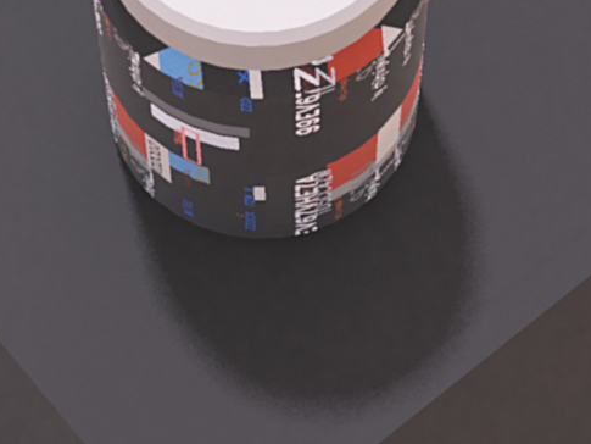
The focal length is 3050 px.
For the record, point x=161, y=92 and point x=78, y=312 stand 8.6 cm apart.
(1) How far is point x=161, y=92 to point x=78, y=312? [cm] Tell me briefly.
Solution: Straight line: 8.6 cm.
